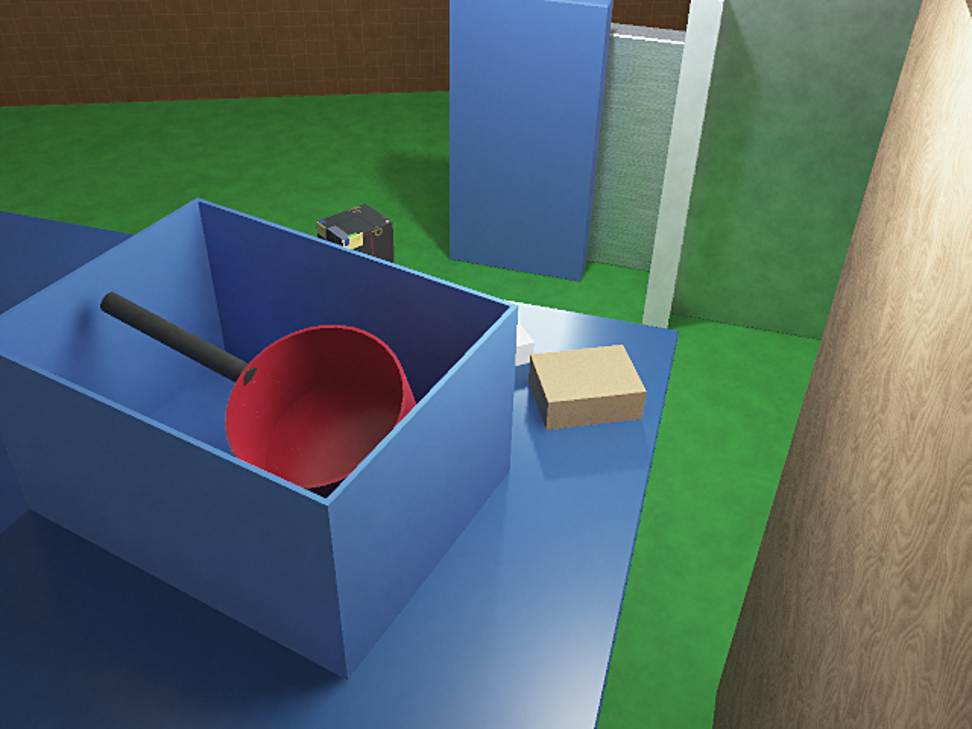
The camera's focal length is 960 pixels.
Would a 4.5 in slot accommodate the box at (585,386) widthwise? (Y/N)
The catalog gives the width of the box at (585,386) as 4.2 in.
Y
